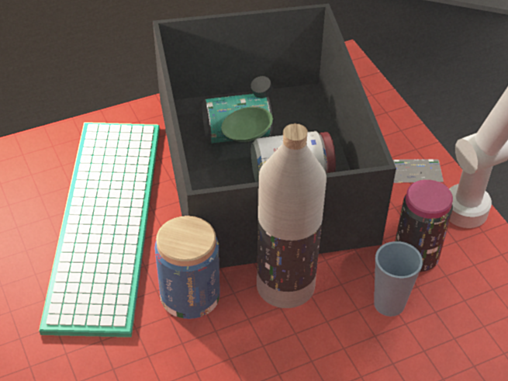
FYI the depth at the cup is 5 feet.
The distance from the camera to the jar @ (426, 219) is 5 feet.
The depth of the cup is 5 feet.
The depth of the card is 6 feet.
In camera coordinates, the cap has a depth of 6 feet.
